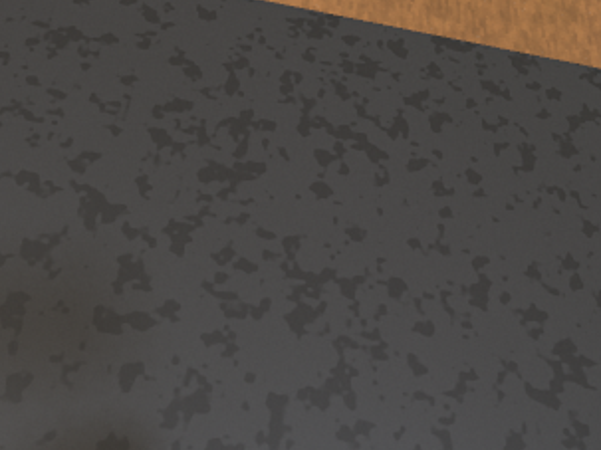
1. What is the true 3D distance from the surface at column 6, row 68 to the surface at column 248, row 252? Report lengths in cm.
About 9.4 centimeters apart.
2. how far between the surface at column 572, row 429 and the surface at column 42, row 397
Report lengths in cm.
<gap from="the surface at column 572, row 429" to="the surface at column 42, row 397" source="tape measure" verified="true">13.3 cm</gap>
13.3 centimeters
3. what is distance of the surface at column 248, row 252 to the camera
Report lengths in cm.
The depth is 17.4 centimeters.
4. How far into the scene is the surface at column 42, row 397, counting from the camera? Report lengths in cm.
Depth: 14.4 centimeters.
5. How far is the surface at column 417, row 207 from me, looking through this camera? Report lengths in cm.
19.3 centimeters.
